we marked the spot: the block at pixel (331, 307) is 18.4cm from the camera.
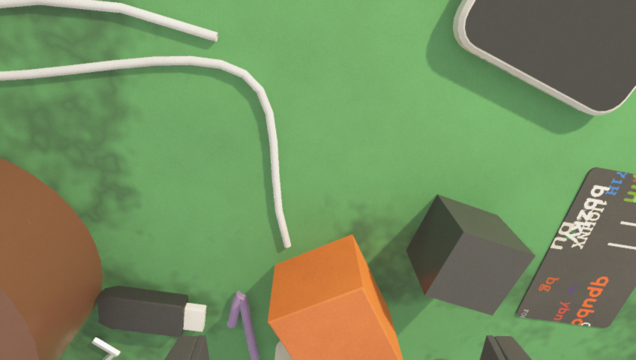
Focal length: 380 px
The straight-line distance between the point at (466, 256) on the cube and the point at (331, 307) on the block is 6.9cm.
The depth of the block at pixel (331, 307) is 18.4cm.
